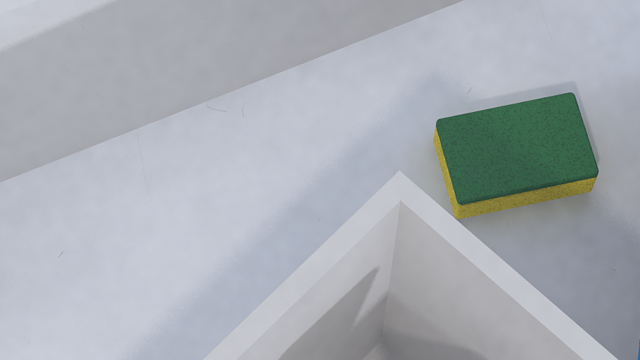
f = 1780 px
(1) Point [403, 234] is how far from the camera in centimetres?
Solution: Close to 91.4 centimetres.
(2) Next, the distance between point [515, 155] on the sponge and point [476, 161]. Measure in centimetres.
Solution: It comes to 2.4 centimetres.
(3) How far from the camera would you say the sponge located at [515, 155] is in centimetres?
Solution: Roughly 110.2 centimetres from the viewpoint.
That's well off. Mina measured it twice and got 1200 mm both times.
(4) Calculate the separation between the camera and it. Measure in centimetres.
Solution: That's 120 centimetres.
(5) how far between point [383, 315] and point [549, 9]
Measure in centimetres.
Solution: Straight line: 28.7 centimetres.
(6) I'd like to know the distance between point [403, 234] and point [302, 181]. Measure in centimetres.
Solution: I get 23.9 centimetres.
